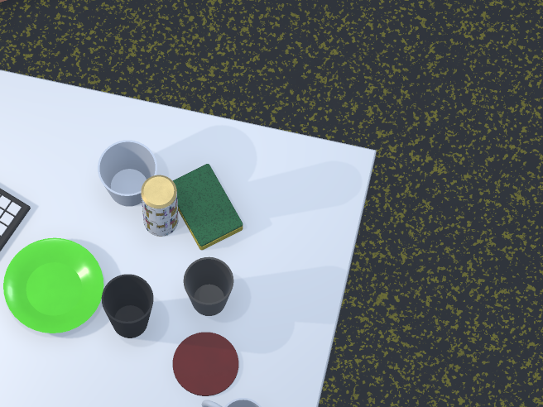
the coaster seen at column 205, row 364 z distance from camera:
4.51 m
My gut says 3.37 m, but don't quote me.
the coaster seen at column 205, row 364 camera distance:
4.51 m
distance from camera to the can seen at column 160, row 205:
4.46 m
